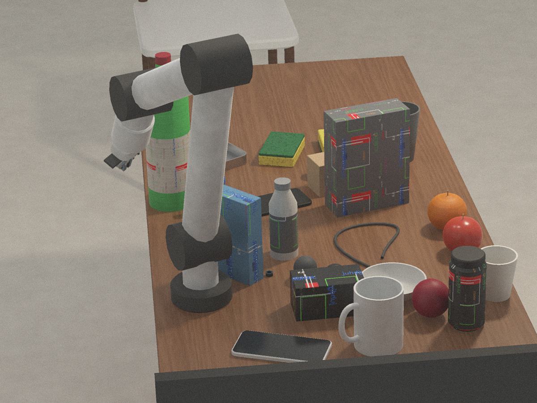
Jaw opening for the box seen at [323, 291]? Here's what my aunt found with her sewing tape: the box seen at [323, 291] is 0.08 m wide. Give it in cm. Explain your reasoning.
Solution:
Real size ≈ 8.0 cm, as given
Answer: 8.0 cm
